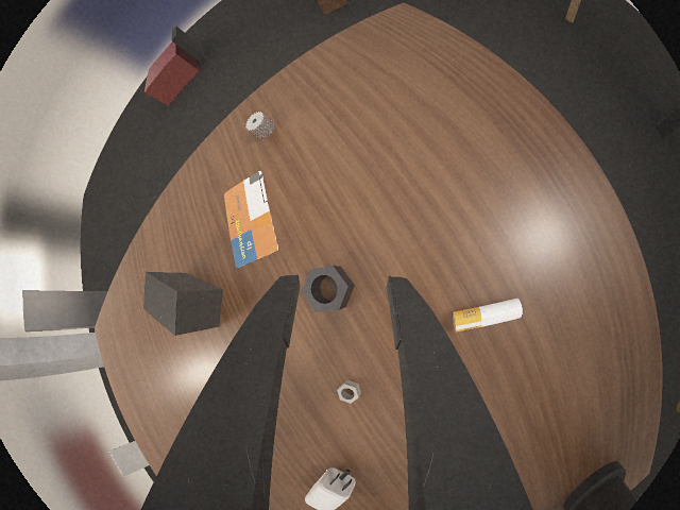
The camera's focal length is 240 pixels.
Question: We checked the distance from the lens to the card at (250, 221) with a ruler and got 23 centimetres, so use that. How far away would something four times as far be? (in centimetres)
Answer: 92

